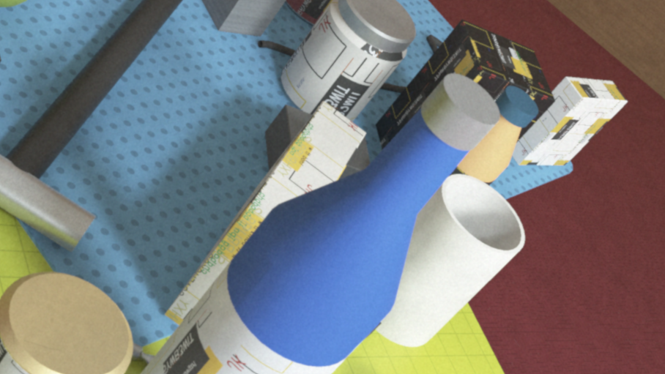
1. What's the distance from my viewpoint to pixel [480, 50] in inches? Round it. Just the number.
37
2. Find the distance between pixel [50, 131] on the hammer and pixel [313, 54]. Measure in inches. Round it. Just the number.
10
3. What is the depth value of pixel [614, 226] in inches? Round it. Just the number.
104
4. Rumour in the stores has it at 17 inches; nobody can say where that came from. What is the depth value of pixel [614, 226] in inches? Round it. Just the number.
104
